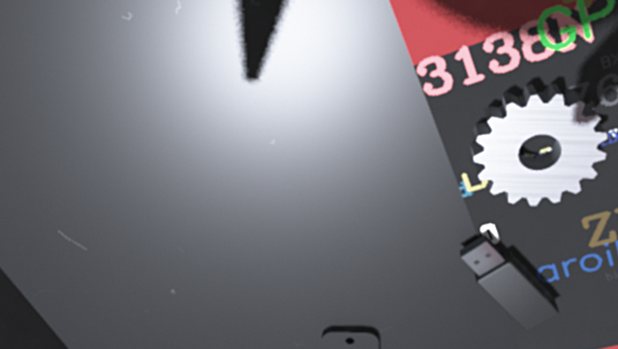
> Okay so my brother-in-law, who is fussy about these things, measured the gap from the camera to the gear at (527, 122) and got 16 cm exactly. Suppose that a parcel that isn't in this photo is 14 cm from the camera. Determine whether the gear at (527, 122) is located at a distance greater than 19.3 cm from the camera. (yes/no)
no
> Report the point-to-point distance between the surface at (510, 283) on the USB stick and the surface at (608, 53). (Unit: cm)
approximately 6.7 cm
